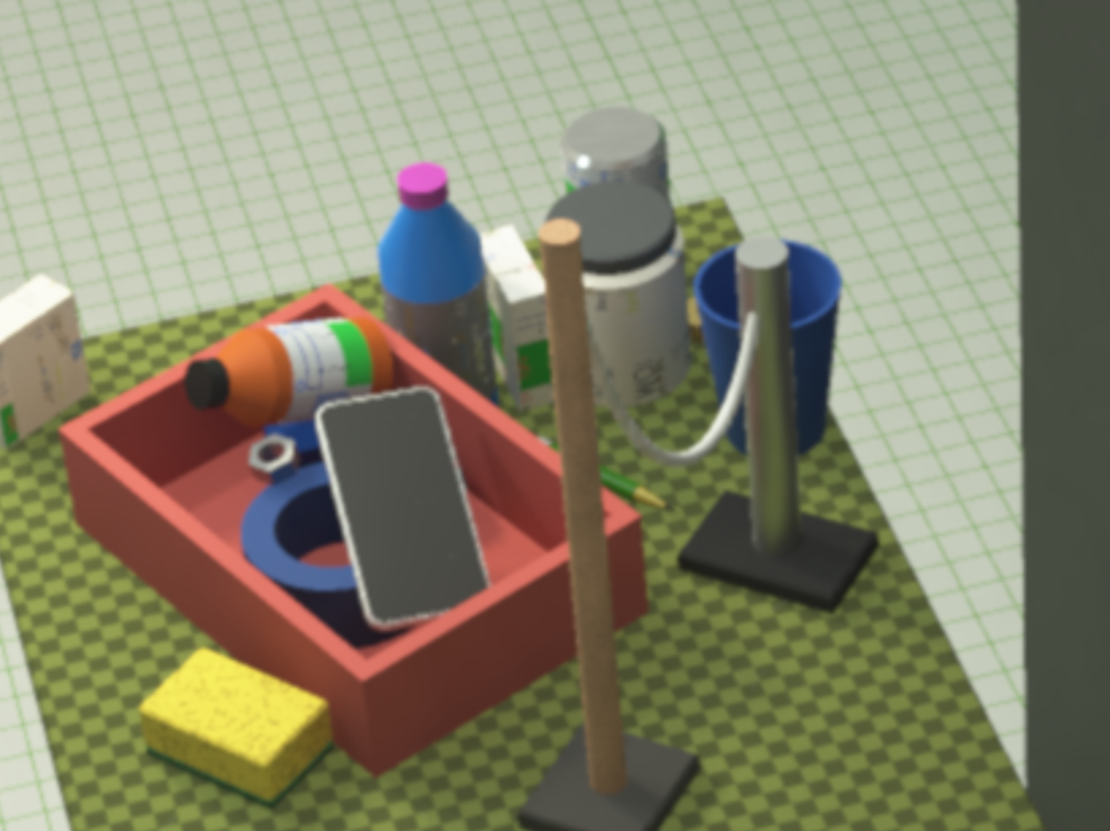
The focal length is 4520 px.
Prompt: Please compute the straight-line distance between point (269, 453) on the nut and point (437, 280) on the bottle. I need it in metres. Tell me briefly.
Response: My estimate is 0.14 metres.

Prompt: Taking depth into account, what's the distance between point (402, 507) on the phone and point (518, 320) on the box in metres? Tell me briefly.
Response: 0.18 metres

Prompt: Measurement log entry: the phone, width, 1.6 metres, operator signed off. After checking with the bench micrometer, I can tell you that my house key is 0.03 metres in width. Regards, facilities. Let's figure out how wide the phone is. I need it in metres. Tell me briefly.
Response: About 0.07 metres, going by the photo. Is 1.6 metres a typo?

